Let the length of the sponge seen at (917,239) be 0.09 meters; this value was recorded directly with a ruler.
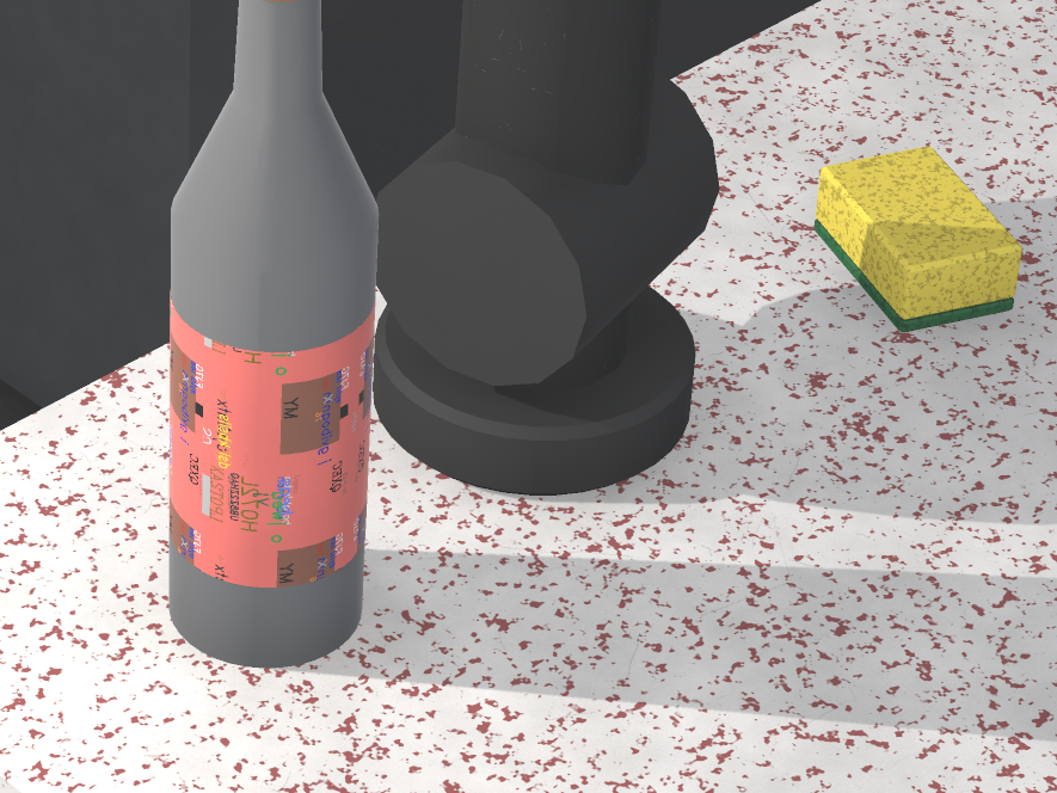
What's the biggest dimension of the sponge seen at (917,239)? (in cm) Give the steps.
Real size = 9.0 cm (from the question)
No estimate is needed, so the answer is 9.0 cm.
